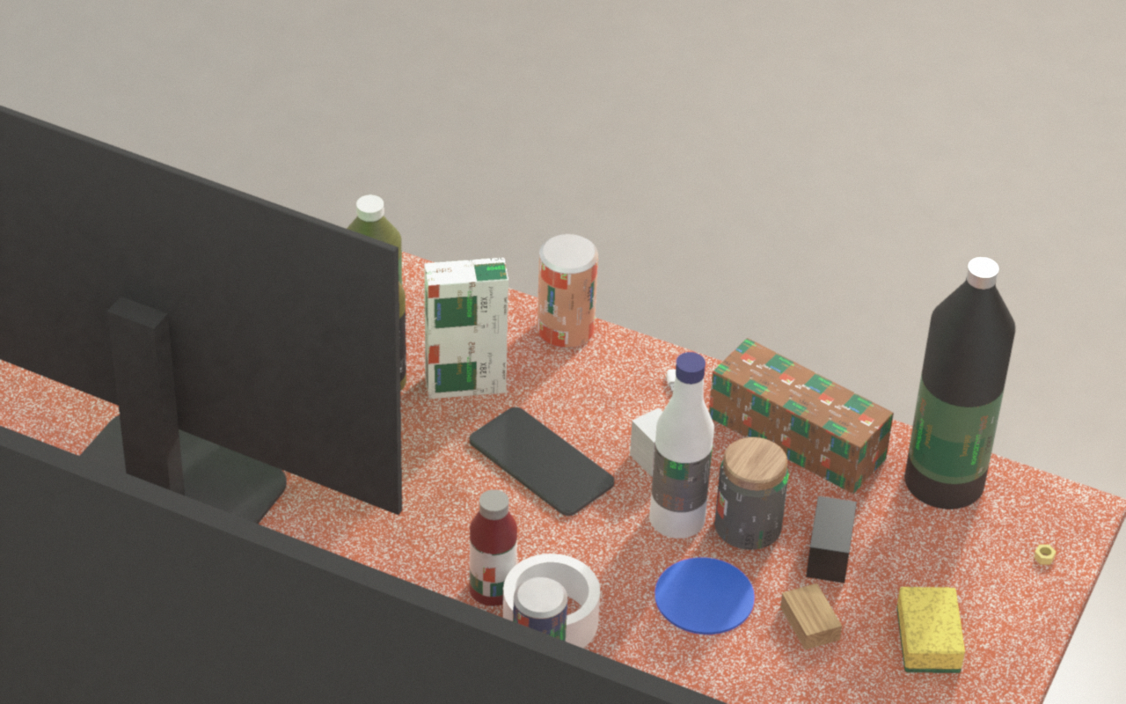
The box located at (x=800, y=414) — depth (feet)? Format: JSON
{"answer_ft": 9.6}
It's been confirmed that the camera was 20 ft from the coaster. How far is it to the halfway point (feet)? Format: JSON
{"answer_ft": 10}
